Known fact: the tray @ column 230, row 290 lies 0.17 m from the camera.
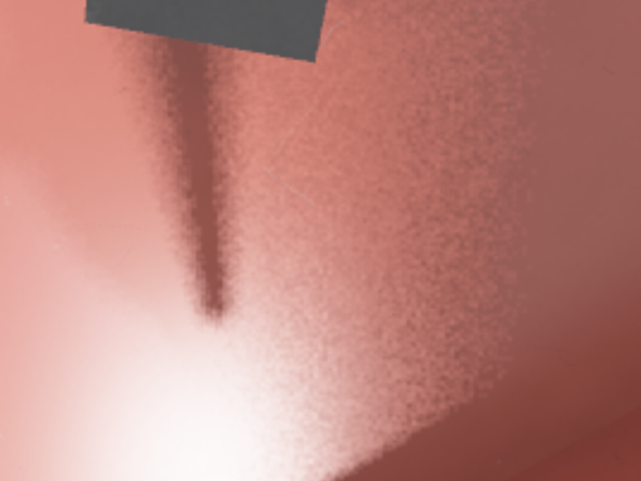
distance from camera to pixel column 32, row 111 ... 0.15 m
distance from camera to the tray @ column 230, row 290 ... 0.17 m
